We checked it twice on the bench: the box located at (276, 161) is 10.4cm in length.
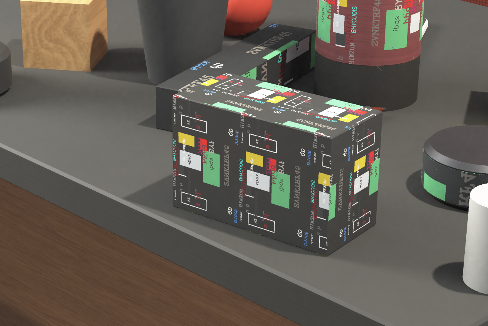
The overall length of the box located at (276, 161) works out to 10.4cm.
